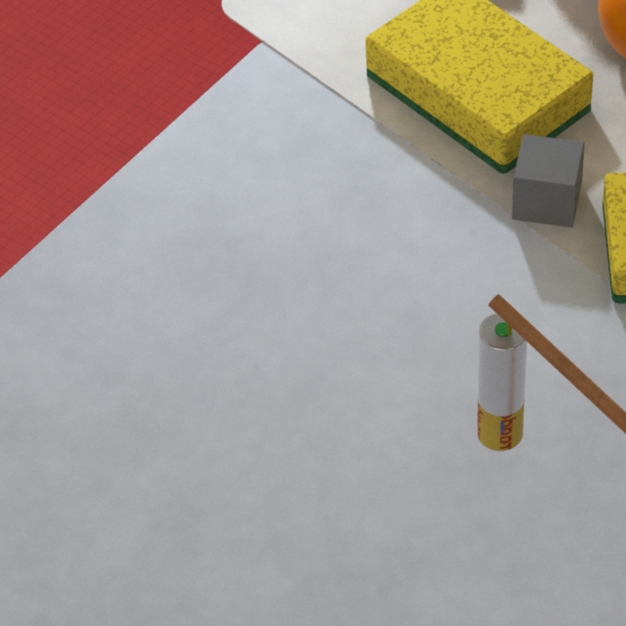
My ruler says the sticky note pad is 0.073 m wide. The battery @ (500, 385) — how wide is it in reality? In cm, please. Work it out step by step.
Depth ≈ 87.2 cm
Endpoints: (478, 381), (524, 382)
Span in the image = √((524 − 478)² + (382 − 381)²) = 46 px
Focal length ≈ 2270 px
Actual span = depth × span in the image ÷ focal length = 87.2 × 46 ÷ 2270 = 1.8 cm
